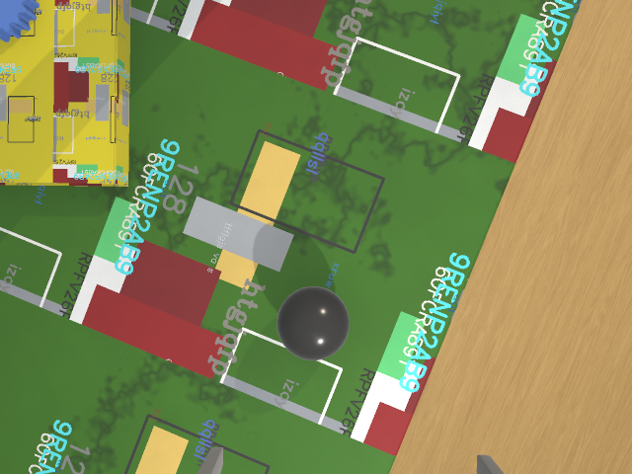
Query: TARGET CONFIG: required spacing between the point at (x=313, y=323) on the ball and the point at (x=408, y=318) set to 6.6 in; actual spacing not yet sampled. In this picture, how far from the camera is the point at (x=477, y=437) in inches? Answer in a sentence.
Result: The point at (x=477, y=437) has a depth from the camera of 37.1 in.
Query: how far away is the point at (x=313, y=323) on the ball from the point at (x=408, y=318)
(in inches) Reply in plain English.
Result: Straight-line distance, the point at (x=313, y=323) on the ball to the point at (x=408, y=318): 2.8 in.
